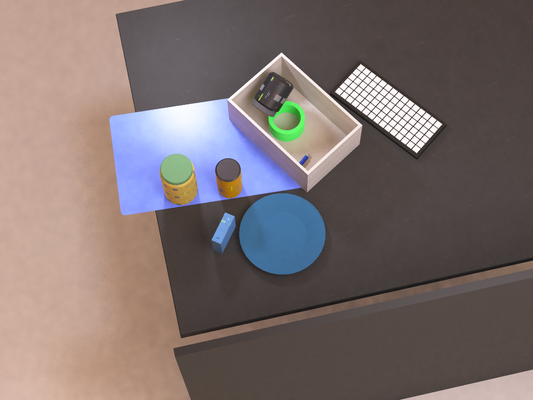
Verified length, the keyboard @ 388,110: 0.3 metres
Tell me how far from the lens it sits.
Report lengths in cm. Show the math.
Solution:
Physical size: about 30.0 cm (as stated)
Endpoints: (345, 77), (432, 142)
Size in the image = sqrt((432 - 345)^2 + (142 - 77)^2) = 109 px
Focal length: about 1140 px
Depth = focal length * physical size / size in the image = 1140 * 30.0 / 109 = 313.8 cm
